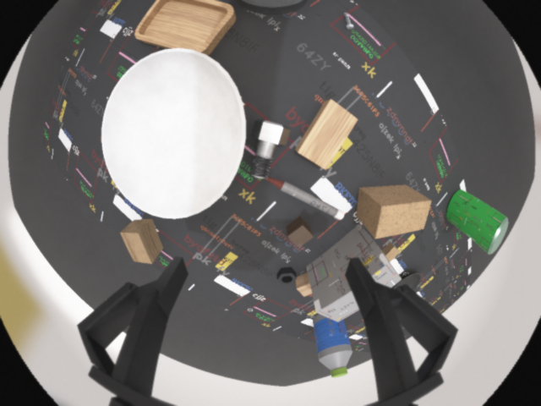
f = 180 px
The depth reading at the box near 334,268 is 21.3 cm.
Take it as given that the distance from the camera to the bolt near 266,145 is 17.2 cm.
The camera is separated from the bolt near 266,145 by 17.2 cm.
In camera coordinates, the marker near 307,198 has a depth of 21.1 cm.
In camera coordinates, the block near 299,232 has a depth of 21.5 cm.
